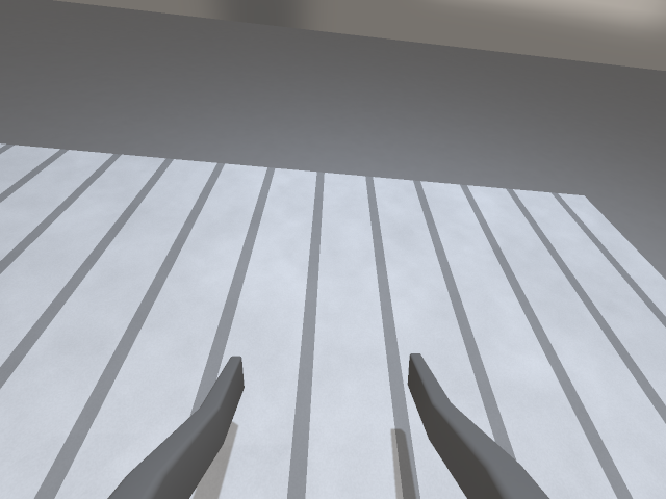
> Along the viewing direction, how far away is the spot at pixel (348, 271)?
Roughly 212 mm
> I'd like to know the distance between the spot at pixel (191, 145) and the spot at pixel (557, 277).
Roughly 1649 mm
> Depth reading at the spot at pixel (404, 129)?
Roughly 1904 mm
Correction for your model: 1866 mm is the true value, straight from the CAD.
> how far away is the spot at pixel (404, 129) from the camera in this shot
1866 mm
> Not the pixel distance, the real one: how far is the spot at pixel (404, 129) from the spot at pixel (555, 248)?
Roughly 1791 mm
